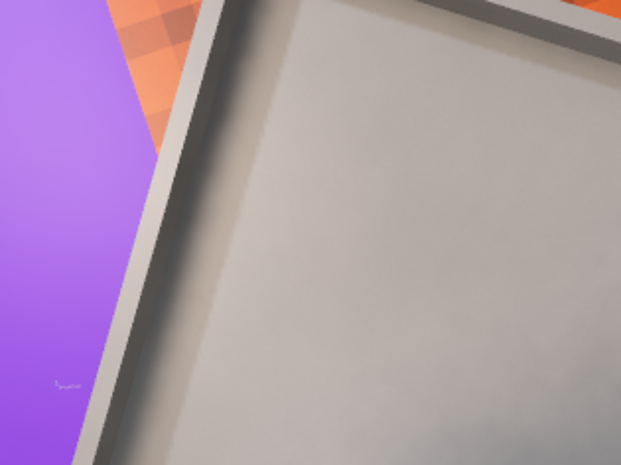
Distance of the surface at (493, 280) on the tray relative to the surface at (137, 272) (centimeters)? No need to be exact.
My estimate is 10 cm.
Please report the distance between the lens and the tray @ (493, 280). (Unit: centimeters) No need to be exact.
About 15 cm.
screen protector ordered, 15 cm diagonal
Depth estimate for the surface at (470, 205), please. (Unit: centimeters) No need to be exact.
The depth is 15 cm.
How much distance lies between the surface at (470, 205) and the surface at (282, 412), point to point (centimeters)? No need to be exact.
Roughly 8 cm.
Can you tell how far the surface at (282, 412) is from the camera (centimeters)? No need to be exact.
16 cm or so.
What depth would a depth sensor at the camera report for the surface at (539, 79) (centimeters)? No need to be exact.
15 cm.
